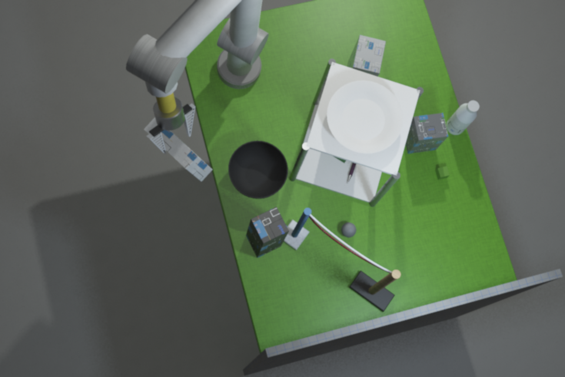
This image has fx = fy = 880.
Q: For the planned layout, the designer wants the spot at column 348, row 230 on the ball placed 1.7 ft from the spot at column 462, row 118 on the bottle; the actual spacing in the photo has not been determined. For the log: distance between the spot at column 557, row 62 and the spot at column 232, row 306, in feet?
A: 4.8 ft
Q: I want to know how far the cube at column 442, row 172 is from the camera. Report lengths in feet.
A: 7.6 ft
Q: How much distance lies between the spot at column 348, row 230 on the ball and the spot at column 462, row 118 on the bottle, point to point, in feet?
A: 1.4 ft
